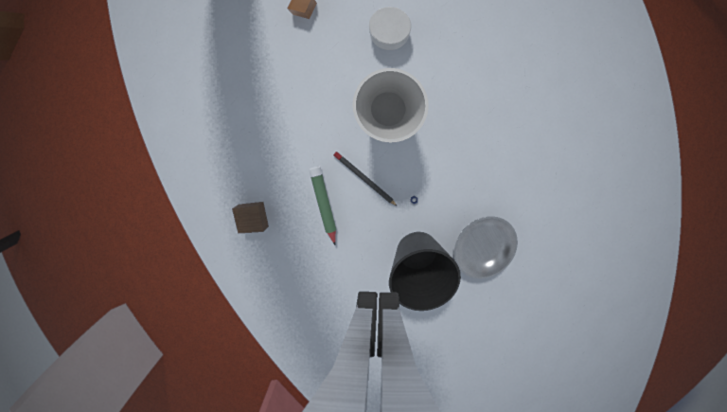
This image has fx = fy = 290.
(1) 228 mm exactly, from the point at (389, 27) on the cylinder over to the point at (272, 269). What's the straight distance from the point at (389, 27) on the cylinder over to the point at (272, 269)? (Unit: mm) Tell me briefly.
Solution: Straight-line distance, the point at (389, 27) on the cylinder to the point at (272, 269): 228 mm.
